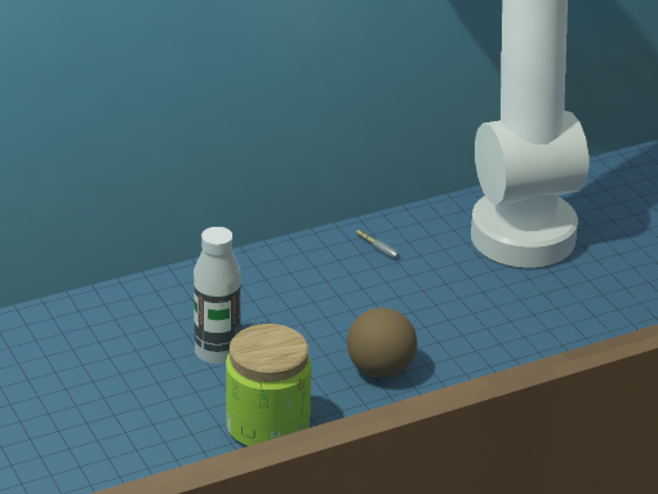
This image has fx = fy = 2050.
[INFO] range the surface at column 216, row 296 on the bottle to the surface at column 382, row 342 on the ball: 0.17 m
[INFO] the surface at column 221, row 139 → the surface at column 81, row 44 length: 0.23 m
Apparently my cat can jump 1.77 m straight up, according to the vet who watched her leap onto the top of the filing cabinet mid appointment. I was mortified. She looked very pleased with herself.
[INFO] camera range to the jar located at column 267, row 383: 1.91 m
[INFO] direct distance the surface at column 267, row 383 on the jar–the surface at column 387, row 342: 0.15 m
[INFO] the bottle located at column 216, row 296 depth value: 2.01 m
